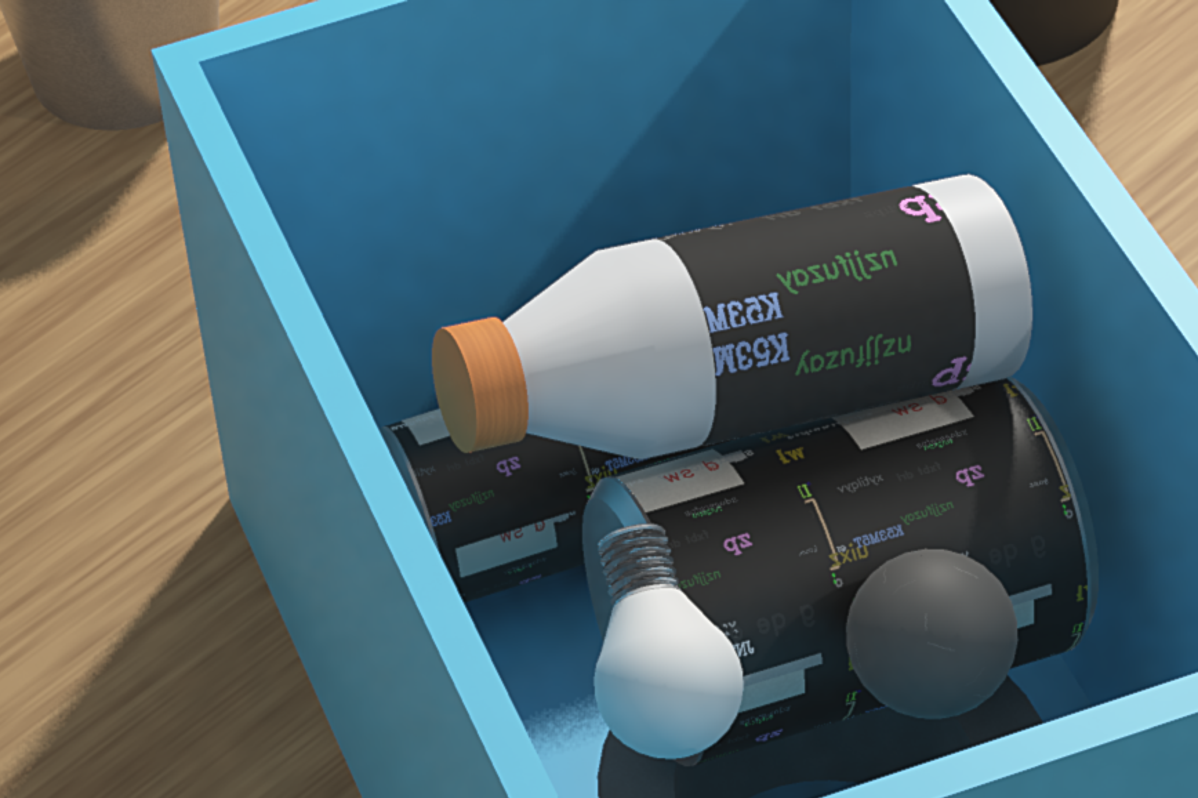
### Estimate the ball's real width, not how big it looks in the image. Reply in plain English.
The ball: about 39 millimetres.

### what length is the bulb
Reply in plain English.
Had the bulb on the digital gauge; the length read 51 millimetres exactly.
51 millimetres.

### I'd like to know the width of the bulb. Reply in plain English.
28 millimetres

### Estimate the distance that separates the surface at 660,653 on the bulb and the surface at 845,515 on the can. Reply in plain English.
69 millimetres

